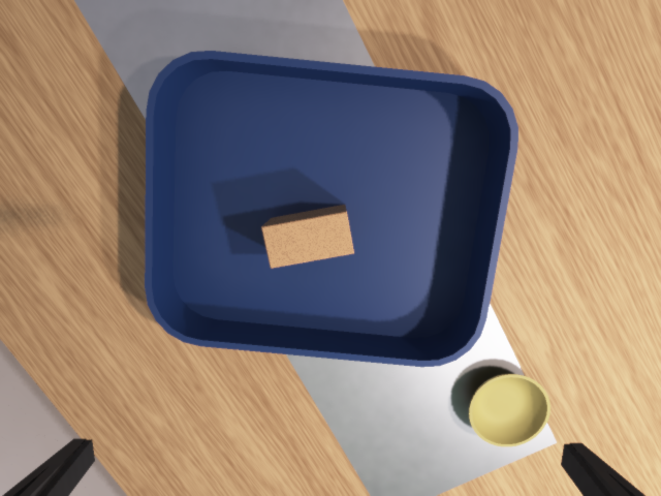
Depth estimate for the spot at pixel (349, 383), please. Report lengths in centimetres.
45.5
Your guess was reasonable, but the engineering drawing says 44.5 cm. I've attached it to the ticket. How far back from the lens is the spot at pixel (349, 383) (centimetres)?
44.5
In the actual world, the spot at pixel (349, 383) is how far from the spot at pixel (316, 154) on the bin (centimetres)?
23.1
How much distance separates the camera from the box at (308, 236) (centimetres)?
35.5
